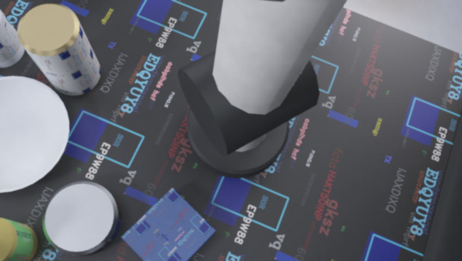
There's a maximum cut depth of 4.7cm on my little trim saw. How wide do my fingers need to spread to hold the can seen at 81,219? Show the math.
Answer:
Distance from the camera ≈ 51.7 cm
Edge pixels: (52, 196), (111, 242)
Size in pixels = √((111 - 52)² + (242 - 196)²) = 75 px
Focal length ≈ 450 px
Physical size = distance from the camera × size in pixels / focal length = 51.7 × 75 / 450 = 8.6 cm
